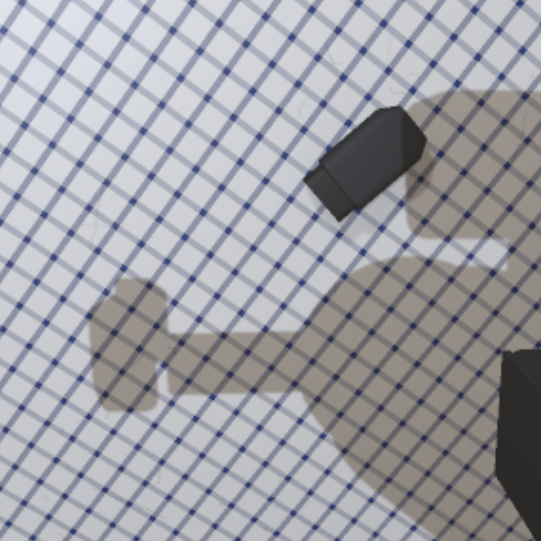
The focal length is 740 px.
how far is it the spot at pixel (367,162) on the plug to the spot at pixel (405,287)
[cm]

5.1 cm

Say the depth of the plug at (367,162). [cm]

24.3 cm

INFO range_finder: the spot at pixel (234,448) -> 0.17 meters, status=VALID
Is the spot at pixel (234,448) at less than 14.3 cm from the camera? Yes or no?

No

